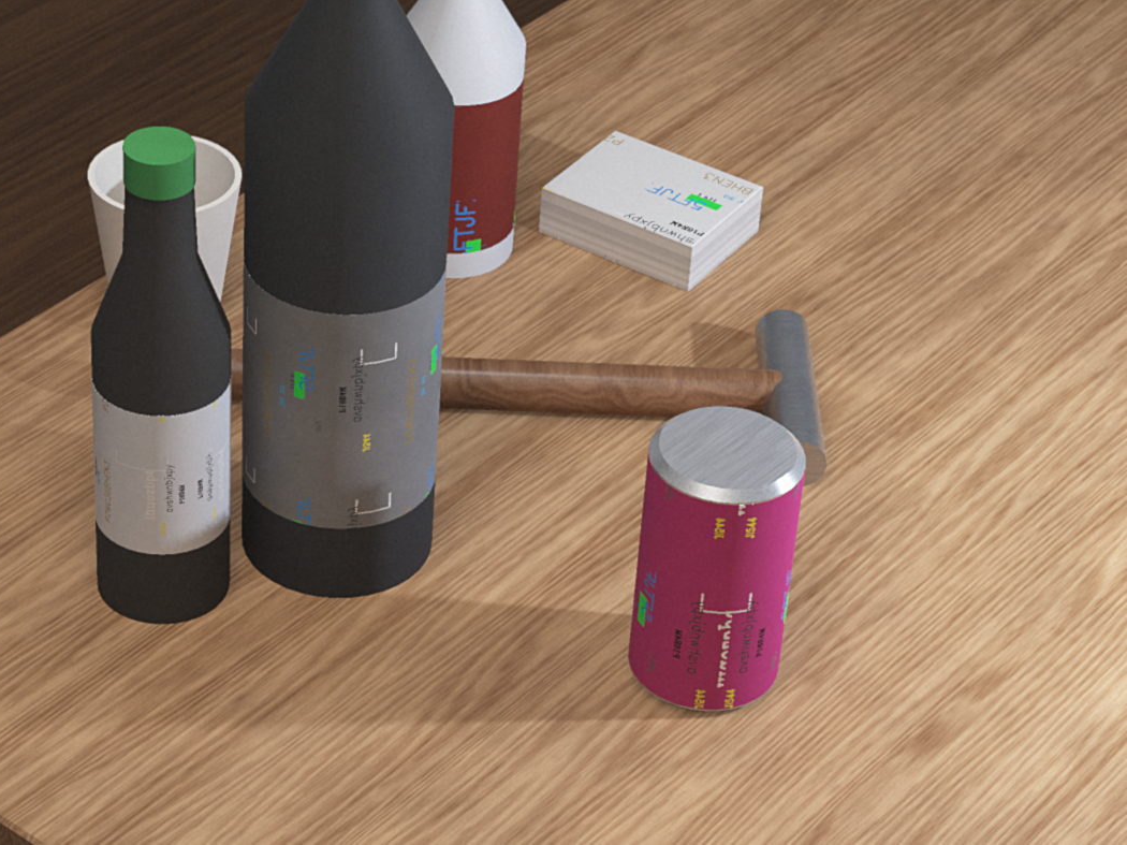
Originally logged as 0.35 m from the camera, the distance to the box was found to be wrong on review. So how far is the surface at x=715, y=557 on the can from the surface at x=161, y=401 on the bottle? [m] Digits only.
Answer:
0.24
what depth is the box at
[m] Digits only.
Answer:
1.71
